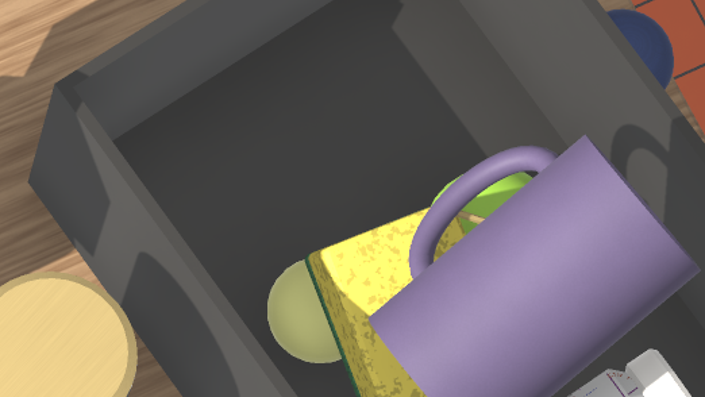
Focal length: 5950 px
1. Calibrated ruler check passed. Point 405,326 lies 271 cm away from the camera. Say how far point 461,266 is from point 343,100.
Approximately 23 cm
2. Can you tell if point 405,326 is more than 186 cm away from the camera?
Yes
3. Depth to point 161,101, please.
Approximately 289 cm
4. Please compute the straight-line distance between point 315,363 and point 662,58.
Approximately 23 cm
